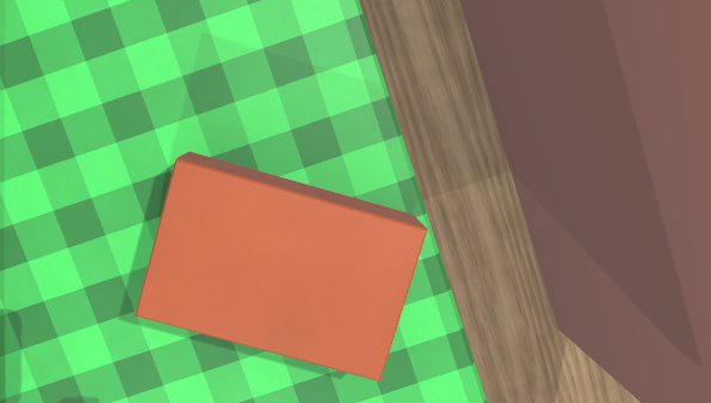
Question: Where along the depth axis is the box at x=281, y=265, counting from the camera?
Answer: about 0.279 m

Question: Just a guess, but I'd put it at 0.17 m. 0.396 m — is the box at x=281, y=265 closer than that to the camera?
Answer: yes

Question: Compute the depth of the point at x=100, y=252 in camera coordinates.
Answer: about 0.308 m

